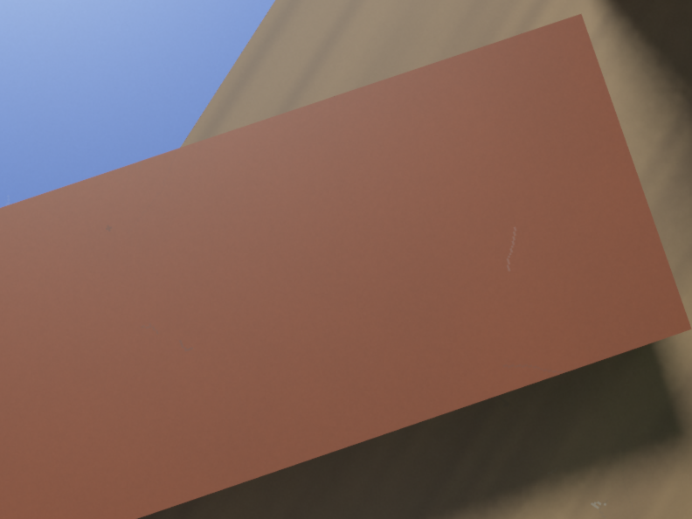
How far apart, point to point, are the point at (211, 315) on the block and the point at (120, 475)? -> About 2.5 cm.
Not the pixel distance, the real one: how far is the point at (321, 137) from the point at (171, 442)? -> ~4.6 cm
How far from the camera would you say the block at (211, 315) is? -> About 33 cm from the camera.
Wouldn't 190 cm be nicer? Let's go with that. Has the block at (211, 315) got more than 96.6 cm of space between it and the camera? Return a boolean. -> false
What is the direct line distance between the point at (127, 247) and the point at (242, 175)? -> I get 1.8 cm.
